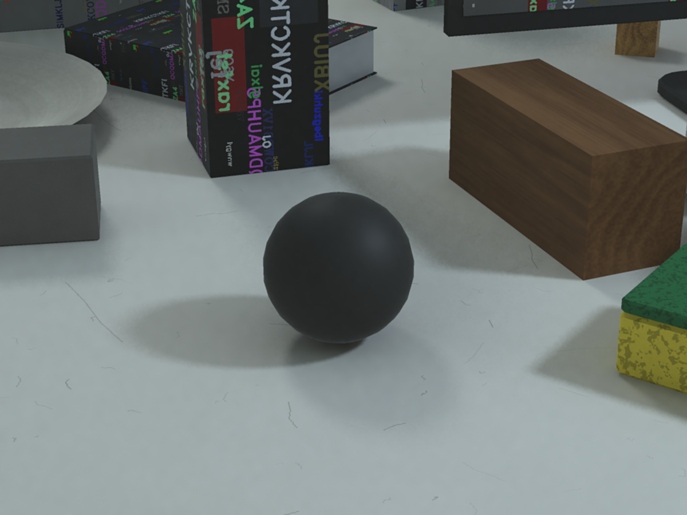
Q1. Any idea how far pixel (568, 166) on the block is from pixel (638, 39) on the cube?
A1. Approx. 14.7 inches

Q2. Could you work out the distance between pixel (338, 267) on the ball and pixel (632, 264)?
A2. Approx. 7 inches

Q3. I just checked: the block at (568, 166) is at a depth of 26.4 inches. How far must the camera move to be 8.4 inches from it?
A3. 18 inches

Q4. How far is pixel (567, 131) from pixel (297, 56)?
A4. Approx. 7.1 inches

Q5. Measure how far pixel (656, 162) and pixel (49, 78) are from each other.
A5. Approx. 17.4 inches

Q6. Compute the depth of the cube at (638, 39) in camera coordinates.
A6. Approx. 39.7 inches

